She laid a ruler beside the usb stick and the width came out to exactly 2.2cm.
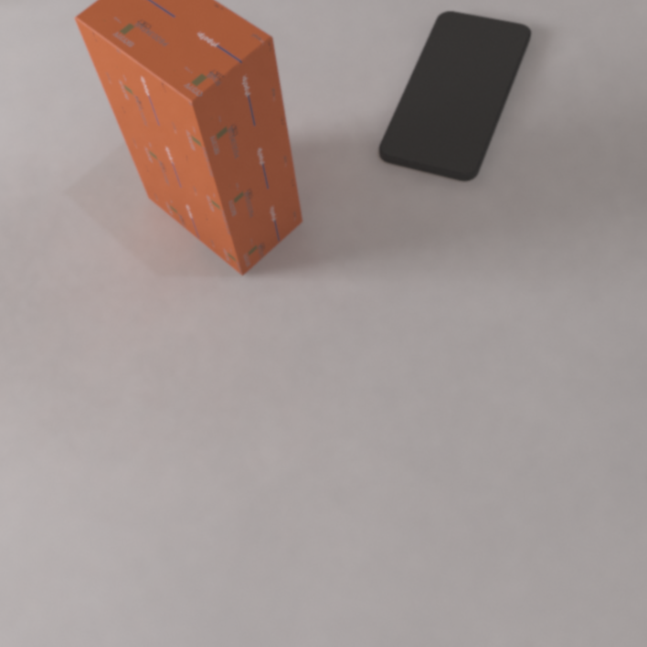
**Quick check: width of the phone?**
7.7cm.

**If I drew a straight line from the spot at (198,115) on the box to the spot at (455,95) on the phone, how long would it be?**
27cm.

